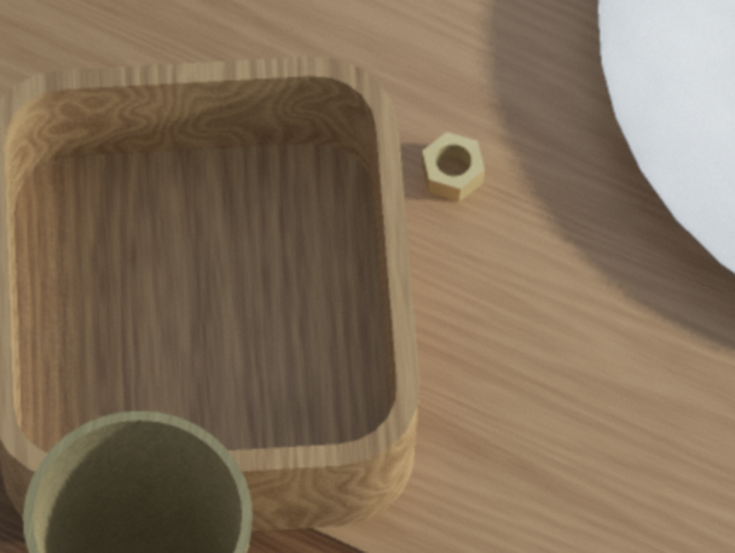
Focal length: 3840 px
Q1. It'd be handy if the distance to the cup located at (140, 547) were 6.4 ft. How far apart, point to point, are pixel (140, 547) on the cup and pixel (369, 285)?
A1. Roughly 0.4 ft.

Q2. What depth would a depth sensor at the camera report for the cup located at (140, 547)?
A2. Roughly 4 ft.

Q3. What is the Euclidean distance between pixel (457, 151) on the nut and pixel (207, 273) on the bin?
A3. Roughly 0.3 ft.

